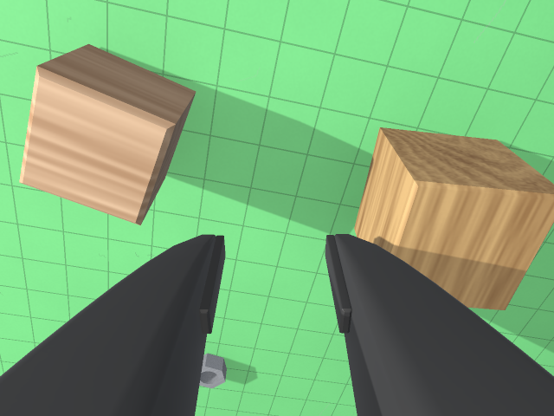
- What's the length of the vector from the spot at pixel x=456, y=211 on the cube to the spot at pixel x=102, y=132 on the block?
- 3in.
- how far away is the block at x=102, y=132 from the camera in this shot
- 4in.
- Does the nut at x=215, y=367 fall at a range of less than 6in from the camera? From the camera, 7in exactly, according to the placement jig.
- Nope.
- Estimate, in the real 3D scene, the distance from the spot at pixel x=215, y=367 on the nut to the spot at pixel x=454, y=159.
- 5in.
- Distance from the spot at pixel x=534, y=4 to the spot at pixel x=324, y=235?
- 4in.
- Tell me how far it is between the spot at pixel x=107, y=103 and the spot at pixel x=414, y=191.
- 3in.
